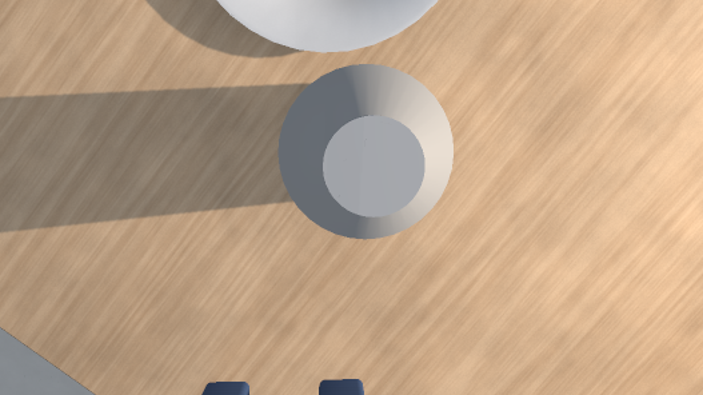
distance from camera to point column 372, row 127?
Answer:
15.6 cm
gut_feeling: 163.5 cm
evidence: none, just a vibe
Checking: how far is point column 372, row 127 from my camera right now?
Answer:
15.6 cm
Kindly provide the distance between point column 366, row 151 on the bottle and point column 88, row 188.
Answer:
23.3 cm
